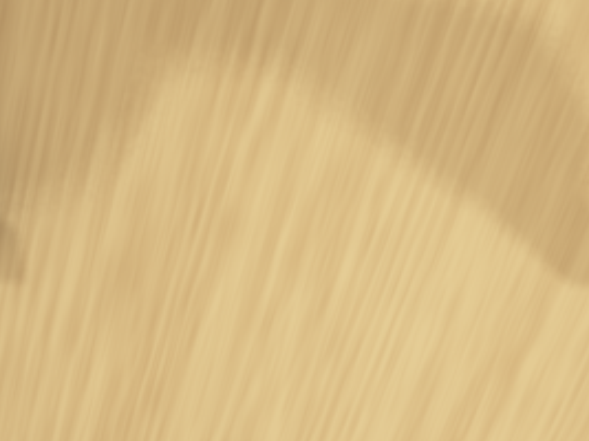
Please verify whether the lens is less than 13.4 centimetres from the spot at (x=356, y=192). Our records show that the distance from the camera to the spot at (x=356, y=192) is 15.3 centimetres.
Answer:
No.
